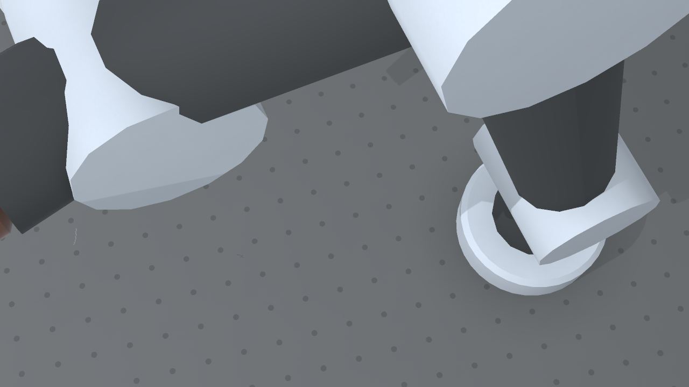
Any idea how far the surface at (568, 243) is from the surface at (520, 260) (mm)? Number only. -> 98
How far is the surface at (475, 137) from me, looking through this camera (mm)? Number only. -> 516
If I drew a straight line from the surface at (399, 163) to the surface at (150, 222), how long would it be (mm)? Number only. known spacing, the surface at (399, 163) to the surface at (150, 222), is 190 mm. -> 190
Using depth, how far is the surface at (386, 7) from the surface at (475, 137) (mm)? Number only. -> 317
